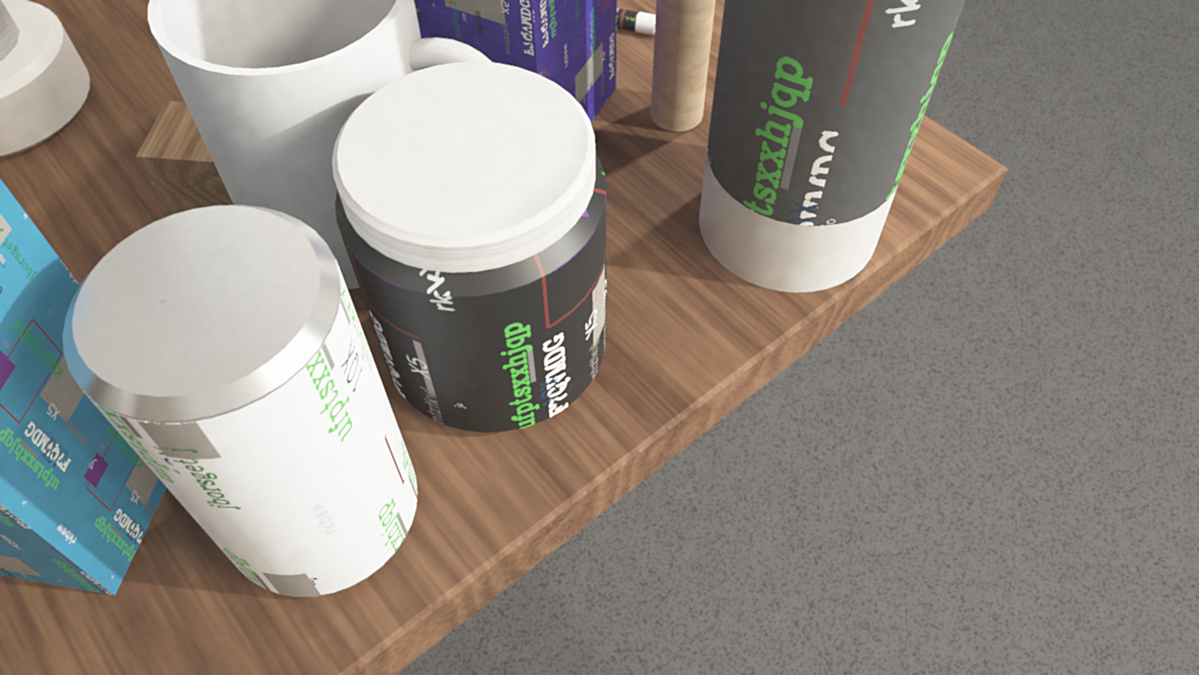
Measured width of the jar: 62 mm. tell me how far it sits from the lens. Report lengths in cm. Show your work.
Actual span ≈ 6.2 cm (given)
Opposite edges: (348, 255), (606, 238)
Span in the image = √((606 − 348)² + (255 − 238)²) = 259 px
Focal length ≈ 930 px
Depth = focal length × actual span ÷ span in the image = 930 × 6.2 ÷ 259 = 22.3 cm
